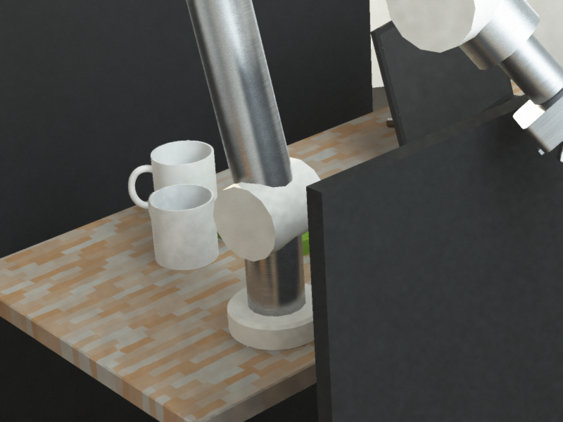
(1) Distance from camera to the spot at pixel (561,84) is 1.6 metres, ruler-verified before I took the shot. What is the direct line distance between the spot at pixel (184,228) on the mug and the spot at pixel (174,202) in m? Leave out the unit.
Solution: 0.1
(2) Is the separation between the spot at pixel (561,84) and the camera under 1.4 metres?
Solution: No.
